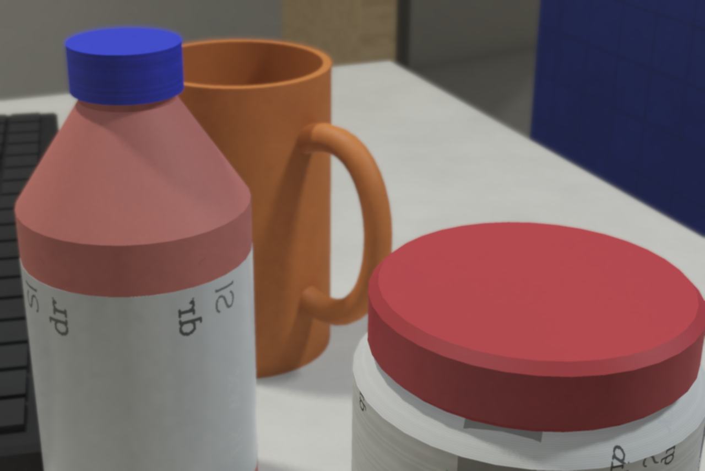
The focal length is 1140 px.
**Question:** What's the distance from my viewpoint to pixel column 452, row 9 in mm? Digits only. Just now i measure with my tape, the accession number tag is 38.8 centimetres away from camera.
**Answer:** 4083

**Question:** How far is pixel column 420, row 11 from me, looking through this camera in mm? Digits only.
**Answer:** 4001

